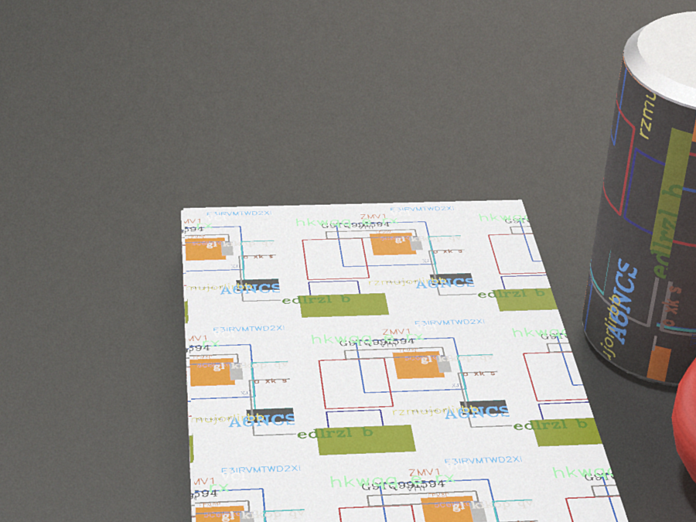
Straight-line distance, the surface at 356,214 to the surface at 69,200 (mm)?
123
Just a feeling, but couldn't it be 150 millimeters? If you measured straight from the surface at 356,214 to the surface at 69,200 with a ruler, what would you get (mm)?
123
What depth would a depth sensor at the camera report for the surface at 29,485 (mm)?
546
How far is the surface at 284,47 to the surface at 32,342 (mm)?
245
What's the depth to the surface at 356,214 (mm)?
647
